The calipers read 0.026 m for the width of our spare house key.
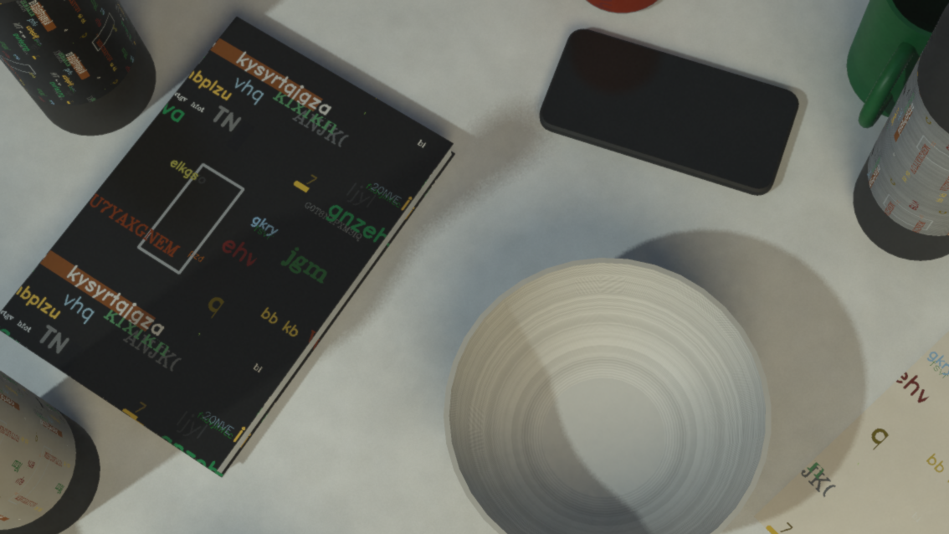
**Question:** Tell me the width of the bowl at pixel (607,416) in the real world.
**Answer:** ~0.175 m

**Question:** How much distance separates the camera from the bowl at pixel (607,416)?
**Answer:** ~0.754 m

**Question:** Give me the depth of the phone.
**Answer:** ~0.805 m

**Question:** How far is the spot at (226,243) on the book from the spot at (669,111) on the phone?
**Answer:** ~0.282 m

